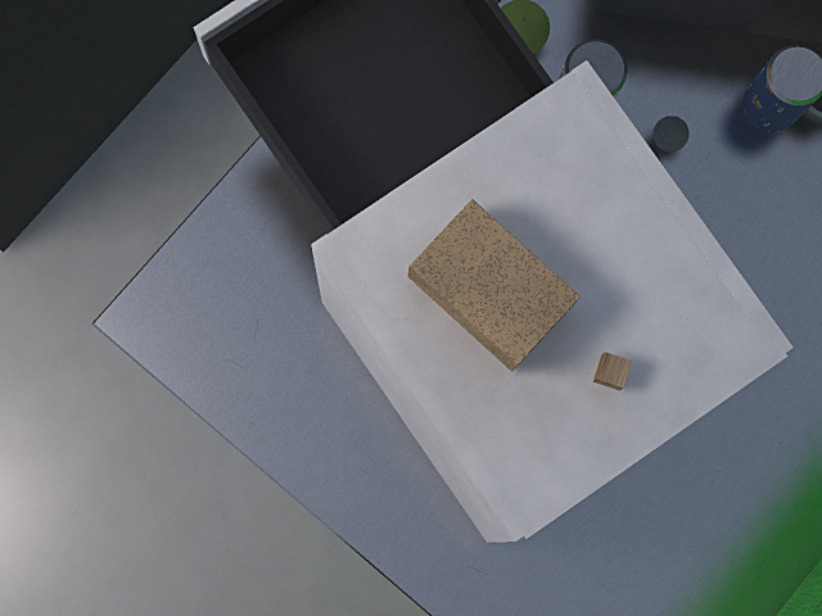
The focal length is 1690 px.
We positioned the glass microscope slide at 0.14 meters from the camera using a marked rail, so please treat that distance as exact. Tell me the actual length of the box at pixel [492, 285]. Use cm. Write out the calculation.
Depth ≈ 143.7 cm
Opposite edges: (438, 235), (546, 334)
Apparent size = √((546 − 438)² + (334 − 235)²) = 147 px
Real size = depth × apparent size ÷ focal length = 143.7 × 147 ÷ 1690 = 12.5 cm
